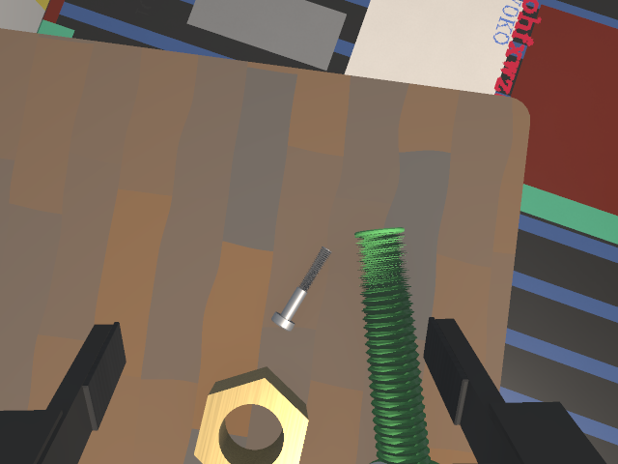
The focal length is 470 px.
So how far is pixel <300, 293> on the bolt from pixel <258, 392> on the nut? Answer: Just about 0.042 metres.
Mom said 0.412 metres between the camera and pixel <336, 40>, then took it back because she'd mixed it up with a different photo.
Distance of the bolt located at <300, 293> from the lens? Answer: About 0.191 metres.
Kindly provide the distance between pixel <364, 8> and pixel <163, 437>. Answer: 0.203 metres or so.
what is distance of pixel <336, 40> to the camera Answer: Close to 0.209 metres.
